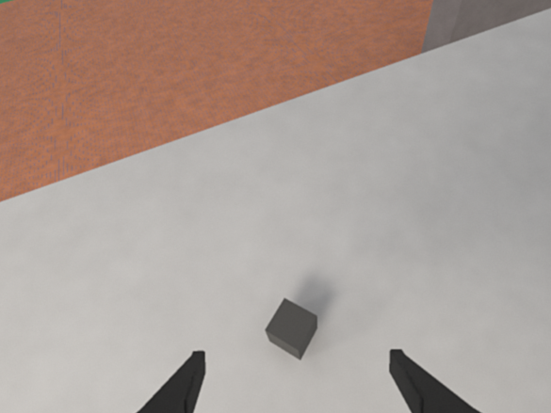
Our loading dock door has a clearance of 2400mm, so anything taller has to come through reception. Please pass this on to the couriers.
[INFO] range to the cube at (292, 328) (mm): 234
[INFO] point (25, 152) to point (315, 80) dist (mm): 1686
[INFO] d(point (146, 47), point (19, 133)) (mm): 1048
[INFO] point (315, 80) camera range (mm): 1999
